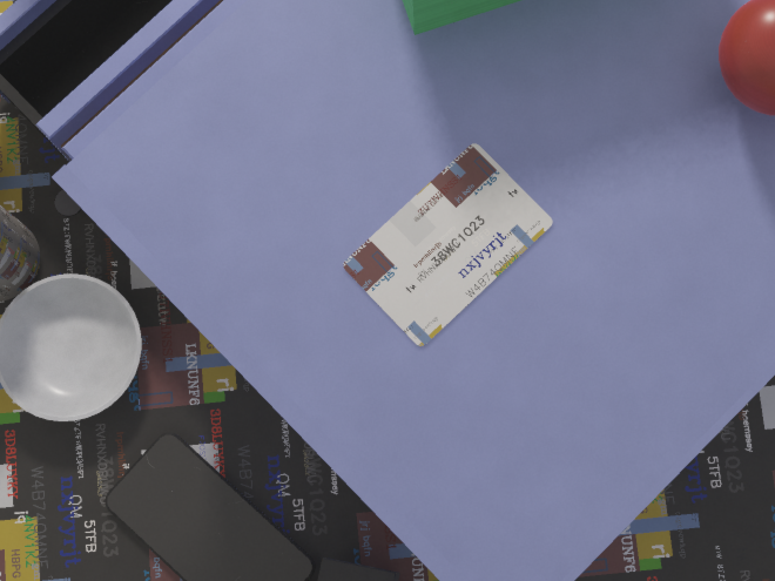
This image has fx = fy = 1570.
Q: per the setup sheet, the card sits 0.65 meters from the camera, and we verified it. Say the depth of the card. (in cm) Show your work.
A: Distance ≈ 65.0 cm (from the question)
There's nothing to calculate: the depth is 65.0 cm.
